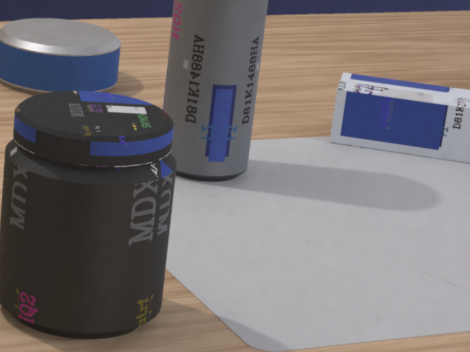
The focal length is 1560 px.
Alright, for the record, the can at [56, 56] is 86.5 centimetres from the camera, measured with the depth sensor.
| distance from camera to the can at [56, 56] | 86.5 centimetres. |
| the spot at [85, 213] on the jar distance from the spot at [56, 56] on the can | 31.7 centimetres. |
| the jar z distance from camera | 56 centimetres. |
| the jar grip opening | 6.3 centimetres. |
